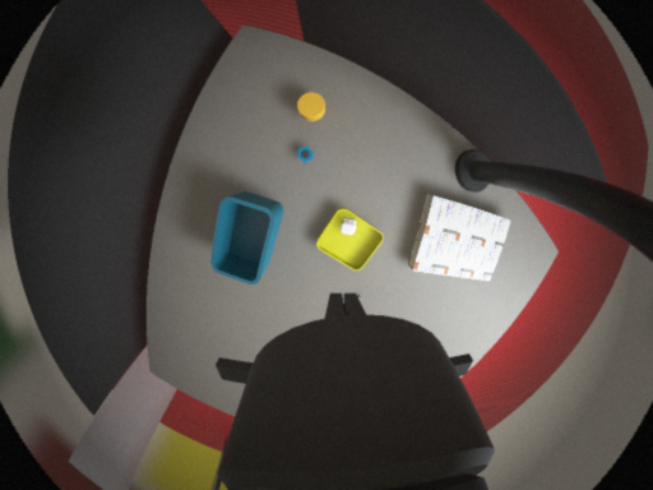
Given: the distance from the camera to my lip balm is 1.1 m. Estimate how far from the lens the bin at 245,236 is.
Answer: The camera is separated from the bin at 245,236 by 0.435 m.
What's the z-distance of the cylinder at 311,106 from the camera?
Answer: The cylinder at 311,106 has a depth from the camera of 0.327 m.
